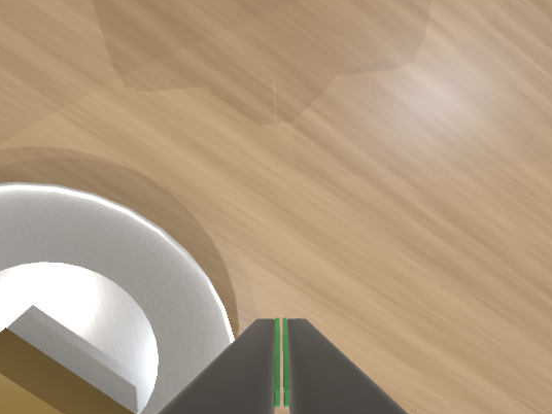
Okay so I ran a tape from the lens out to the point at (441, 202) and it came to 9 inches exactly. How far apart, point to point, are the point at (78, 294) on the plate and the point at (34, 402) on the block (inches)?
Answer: 1.9
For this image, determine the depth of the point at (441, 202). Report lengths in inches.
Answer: 9
